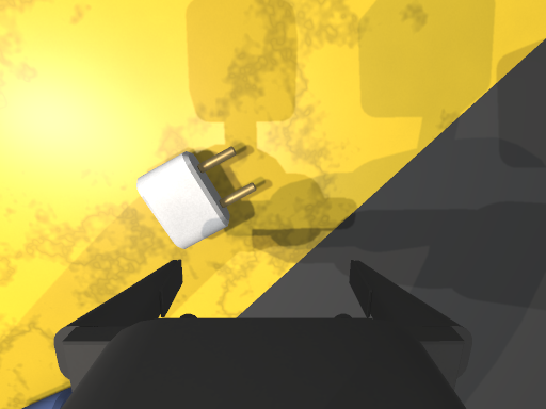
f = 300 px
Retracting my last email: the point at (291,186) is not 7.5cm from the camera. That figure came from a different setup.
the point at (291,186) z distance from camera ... 15.5cm
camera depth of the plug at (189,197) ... 13.1cm
